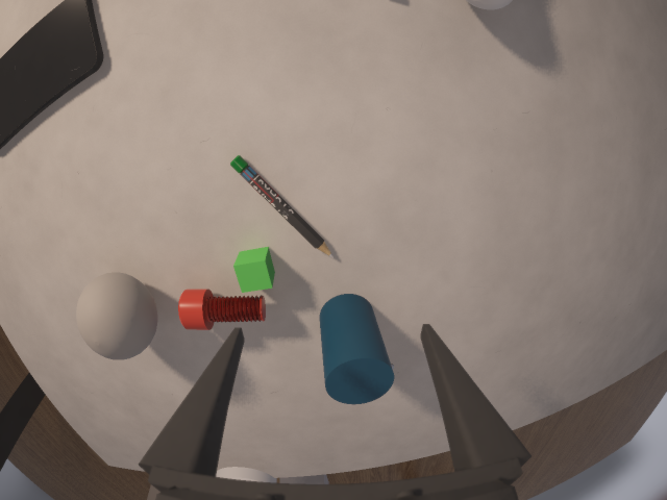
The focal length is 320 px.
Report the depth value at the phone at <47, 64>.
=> approximately 14.1 centimetres
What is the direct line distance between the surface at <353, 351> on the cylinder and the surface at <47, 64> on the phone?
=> approximately 30.3 centimetres
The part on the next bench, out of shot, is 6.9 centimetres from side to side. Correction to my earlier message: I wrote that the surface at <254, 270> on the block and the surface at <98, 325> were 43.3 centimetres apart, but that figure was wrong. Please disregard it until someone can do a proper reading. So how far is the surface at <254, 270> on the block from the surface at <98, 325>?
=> approximately 11.7 centimetres
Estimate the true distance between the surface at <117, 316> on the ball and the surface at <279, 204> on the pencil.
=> approximately 13.4 centimetres
